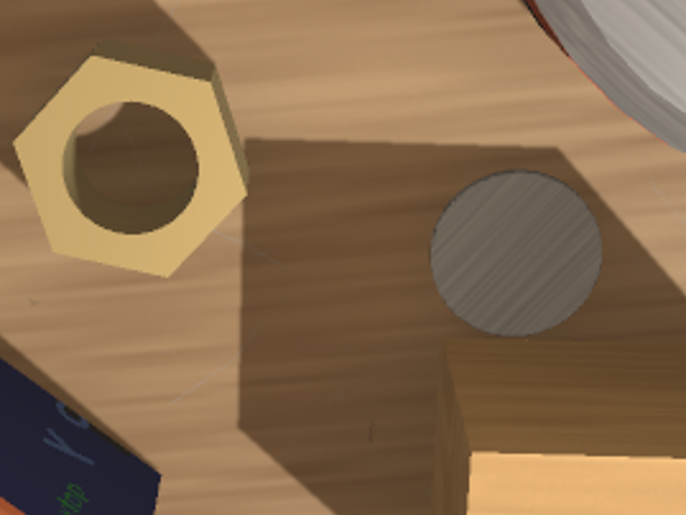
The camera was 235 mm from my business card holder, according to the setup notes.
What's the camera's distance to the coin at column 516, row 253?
It's roughly 222 mm from the lens.

